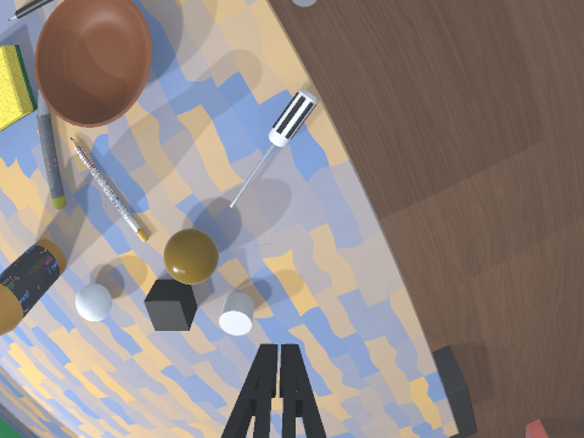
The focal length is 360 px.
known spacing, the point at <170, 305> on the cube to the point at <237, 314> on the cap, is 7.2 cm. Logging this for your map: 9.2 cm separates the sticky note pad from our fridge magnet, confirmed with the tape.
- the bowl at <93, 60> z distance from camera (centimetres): 28.3
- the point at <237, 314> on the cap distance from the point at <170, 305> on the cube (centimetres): 7.2
